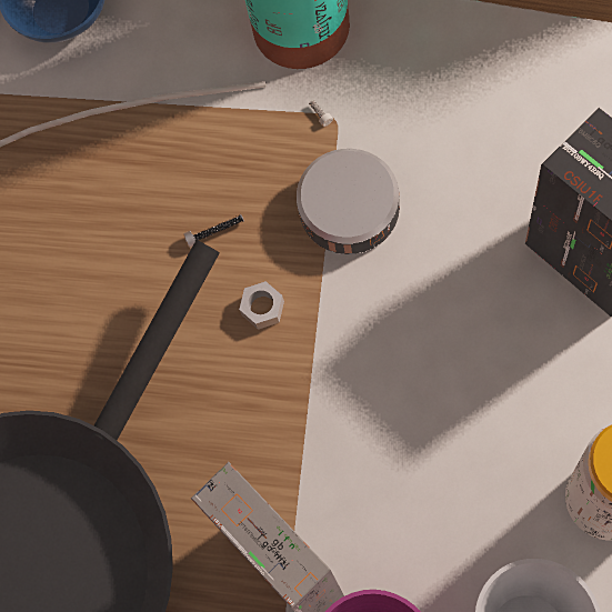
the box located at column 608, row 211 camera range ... 36.6 inches
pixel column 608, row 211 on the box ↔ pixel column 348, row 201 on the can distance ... 9.3 inches
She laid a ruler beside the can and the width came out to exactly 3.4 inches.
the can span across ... 3.4 inches
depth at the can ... 44.6 inches
